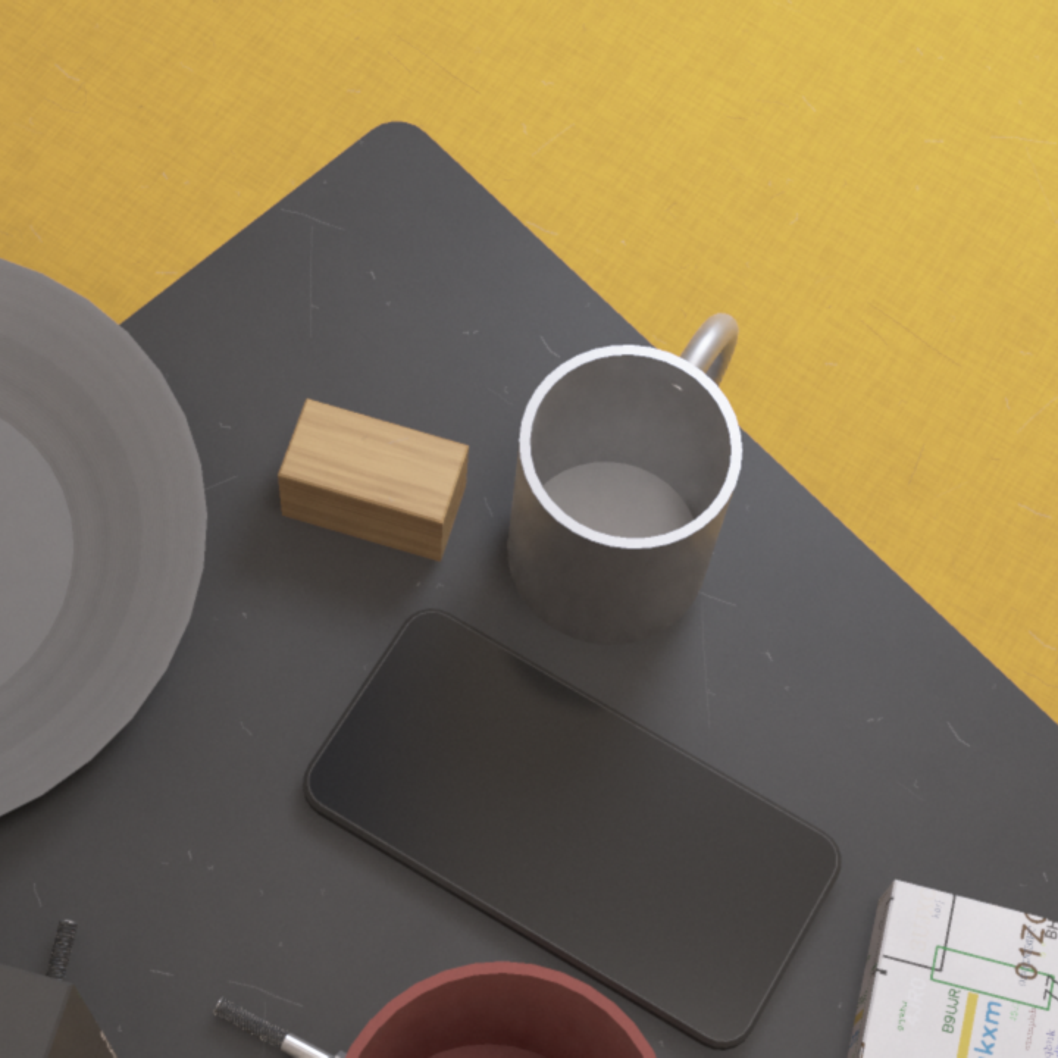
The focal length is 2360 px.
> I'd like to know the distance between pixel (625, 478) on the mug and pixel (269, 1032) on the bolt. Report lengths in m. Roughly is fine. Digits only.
0.22
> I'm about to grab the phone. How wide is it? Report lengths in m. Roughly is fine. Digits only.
0.08
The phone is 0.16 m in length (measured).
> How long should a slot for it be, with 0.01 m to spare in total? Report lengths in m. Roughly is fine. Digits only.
0.17
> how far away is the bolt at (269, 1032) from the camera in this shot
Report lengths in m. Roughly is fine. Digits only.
0.71
